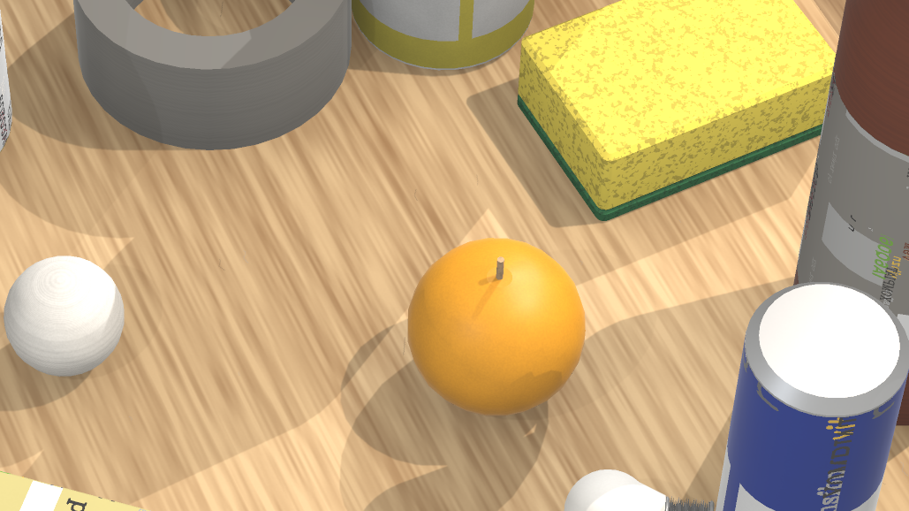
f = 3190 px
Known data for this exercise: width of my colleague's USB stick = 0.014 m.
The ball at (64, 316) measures 0.043 m across.
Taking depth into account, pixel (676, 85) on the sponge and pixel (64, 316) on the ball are 0.251 m apart.
